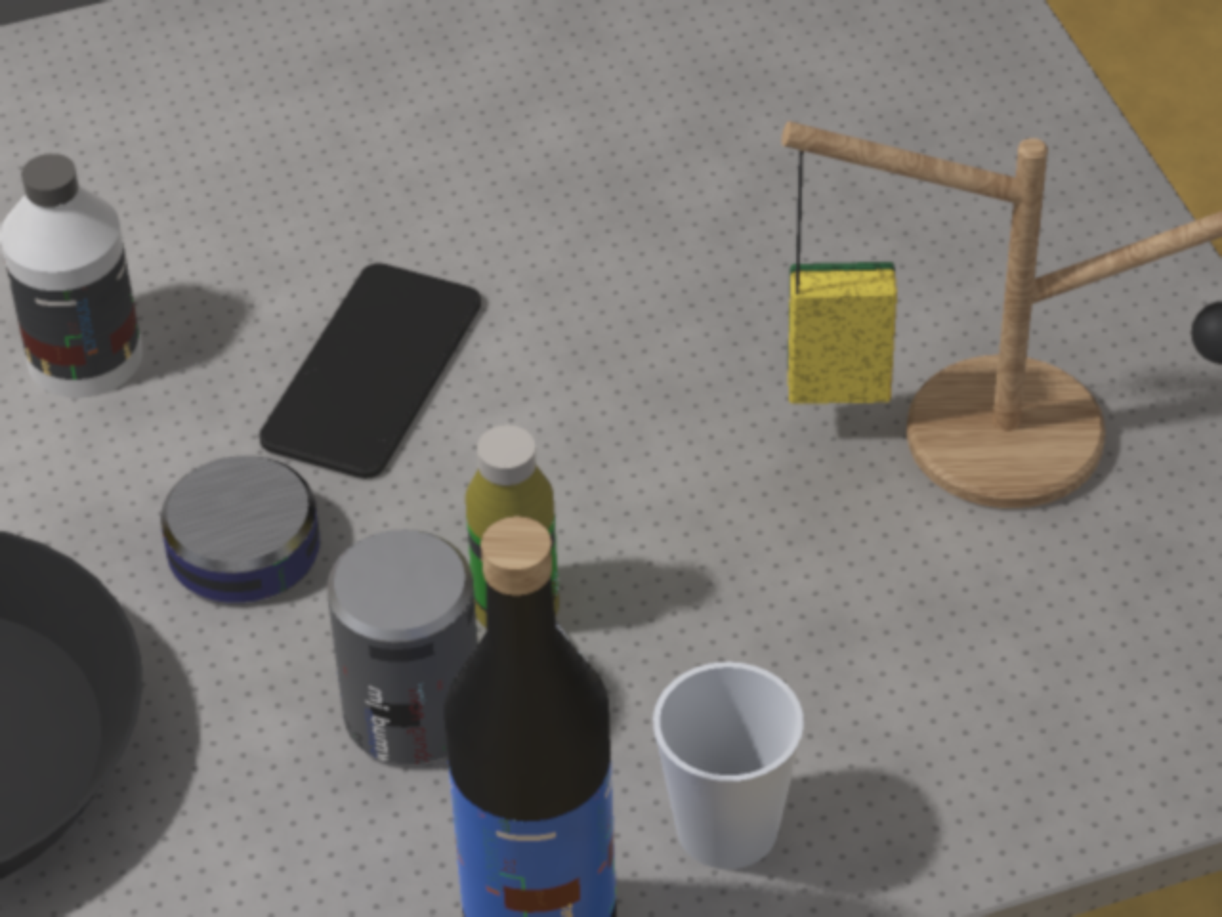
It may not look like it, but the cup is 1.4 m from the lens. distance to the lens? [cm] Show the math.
Depth = 140.0 cm, as given
So the depth is 140.0 cm.
